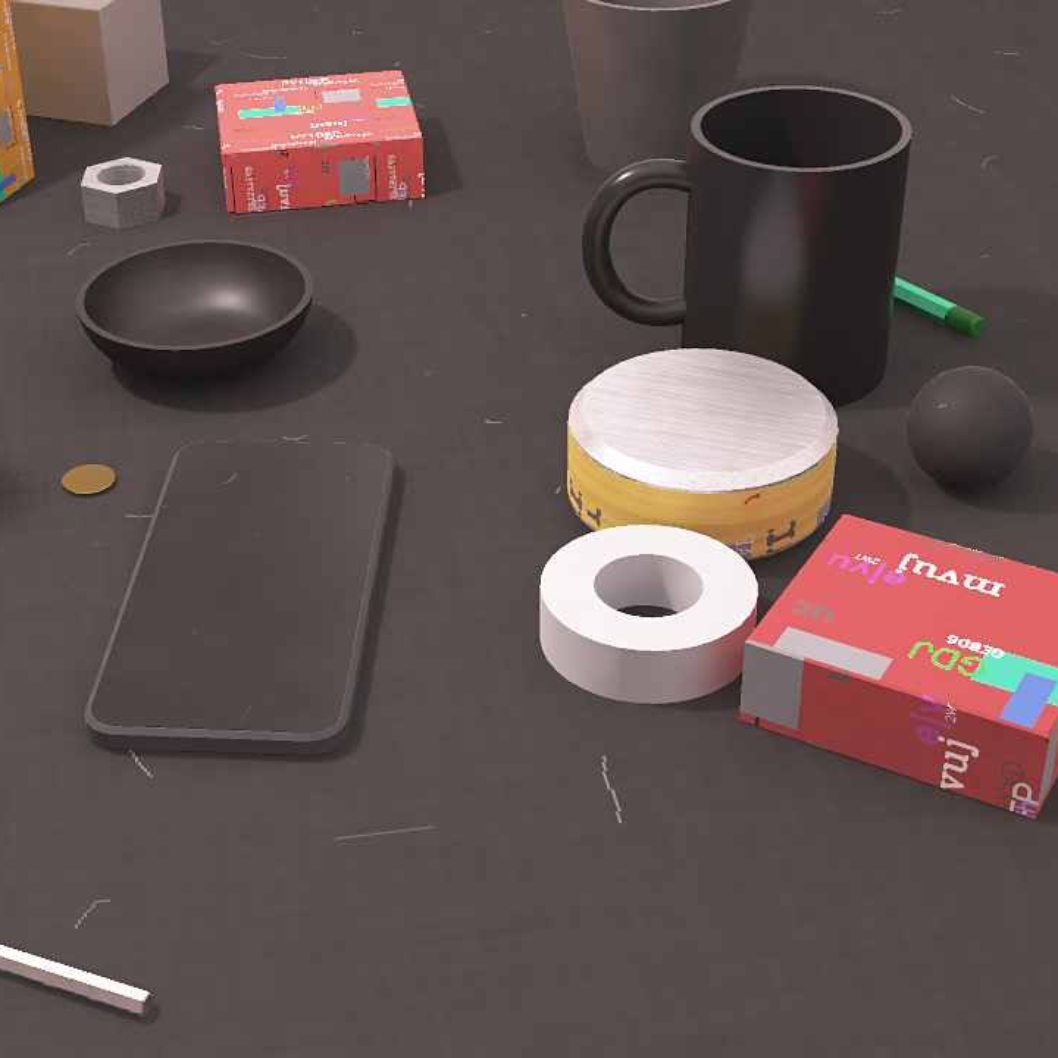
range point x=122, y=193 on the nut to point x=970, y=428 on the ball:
37.4 centimetres
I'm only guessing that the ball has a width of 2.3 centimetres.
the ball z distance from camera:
64.4 centimetres
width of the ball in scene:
3.9 centimetres
